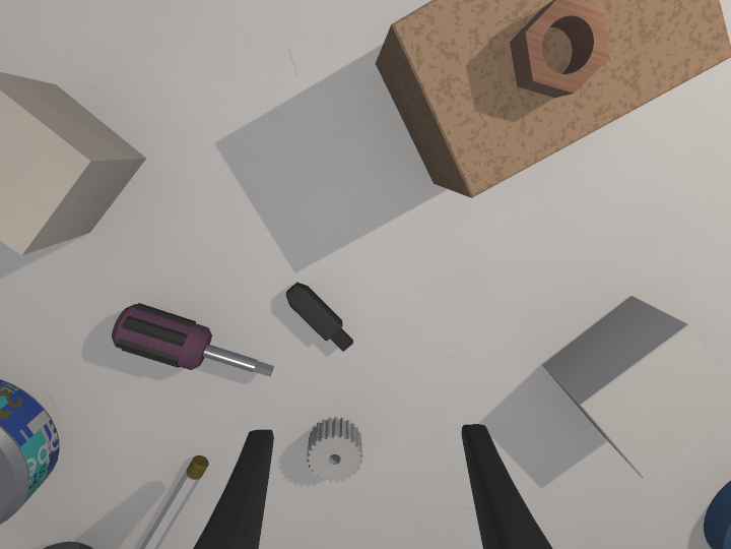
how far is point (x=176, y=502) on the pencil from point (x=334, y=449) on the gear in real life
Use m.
approx. 0.108 metres
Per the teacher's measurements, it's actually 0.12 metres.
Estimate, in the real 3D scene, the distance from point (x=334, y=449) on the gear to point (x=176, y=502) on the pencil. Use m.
0.12 metres
